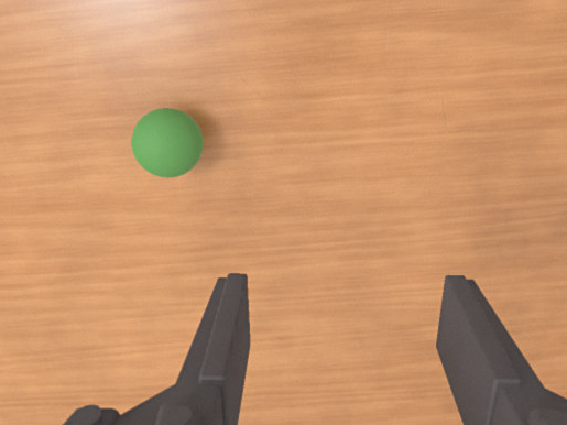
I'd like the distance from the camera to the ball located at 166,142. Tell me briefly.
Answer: 284 mm.
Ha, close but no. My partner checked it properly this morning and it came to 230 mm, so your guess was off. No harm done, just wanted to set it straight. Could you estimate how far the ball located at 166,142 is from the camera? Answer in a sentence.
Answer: It's 230 mm away.
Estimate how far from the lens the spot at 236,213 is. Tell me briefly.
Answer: Depth: 280 mm.
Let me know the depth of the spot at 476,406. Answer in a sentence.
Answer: The depth is 83 mm.
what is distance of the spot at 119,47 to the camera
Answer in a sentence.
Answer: The depth is 246 mm.
